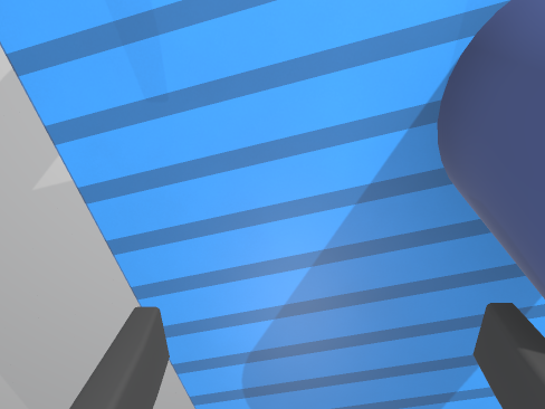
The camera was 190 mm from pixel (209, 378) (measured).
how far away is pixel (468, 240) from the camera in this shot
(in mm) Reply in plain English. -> It's 152 mm away.
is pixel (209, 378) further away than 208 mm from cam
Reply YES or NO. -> NO
